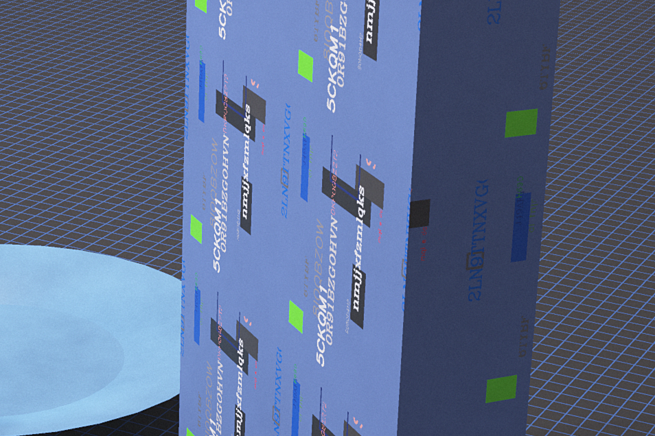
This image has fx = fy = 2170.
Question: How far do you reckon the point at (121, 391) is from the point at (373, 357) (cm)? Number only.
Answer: 28.8

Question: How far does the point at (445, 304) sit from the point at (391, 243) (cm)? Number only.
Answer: 2.9

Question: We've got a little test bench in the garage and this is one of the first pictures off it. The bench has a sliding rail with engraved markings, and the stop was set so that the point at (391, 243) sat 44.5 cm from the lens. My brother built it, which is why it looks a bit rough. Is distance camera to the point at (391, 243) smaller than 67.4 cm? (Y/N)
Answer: Y

